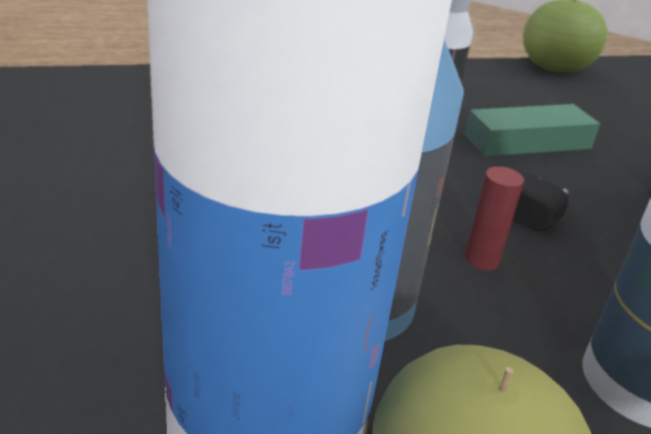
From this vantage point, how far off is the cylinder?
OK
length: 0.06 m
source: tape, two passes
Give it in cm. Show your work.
Actual span = 6.0 cm (from the question)
Edge pixels: (479, 268), (507, 168)
Apparent span = sqrt((507 - 479)^2 + (268 - 168)^2) = 104 px
Focal length ≈ 640 px
Distance = focal length * actual span / apparent span = 640 * 6.0 / 104 = 36.9 cm
